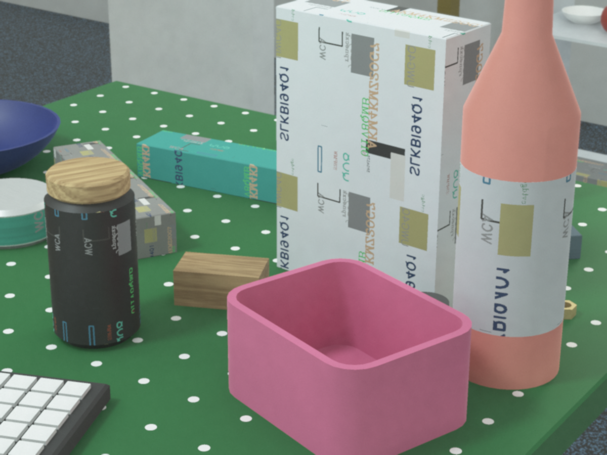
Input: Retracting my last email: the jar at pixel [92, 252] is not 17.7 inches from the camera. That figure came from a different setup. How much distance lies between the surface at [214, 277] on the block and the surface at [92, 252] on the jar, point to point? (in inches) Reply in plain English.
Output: I get 4.7 inches.
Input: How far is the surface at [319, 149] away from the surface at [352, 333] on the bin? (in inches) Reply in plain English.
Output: About 6.1 inches, straight-line.
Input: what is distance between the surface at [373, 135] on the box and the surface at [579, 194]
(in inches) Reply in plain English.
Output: About 13.2 inches, straight-line.
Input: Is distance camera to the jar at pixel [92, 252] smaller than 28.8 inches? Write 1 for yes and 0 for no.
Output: 0
